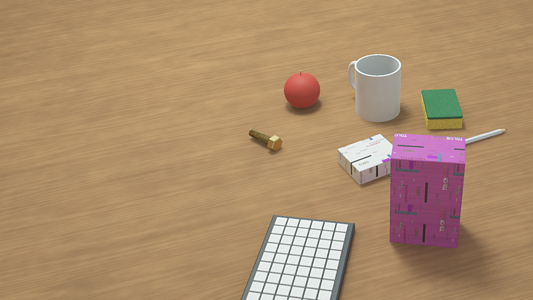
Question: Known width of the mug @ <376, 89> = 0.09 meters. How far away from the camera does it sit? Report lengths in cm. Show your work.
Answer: Physical size: about 9.0 cm (given)
Opposite edges: (352, 88), (400, 88)
Apparent size = 400 - 352 = 48 px
Focal length: about 630 px
Distance from the camera = focal length * physical size / apparent size = 630 * 9.0 / 48 = 118.1 cm
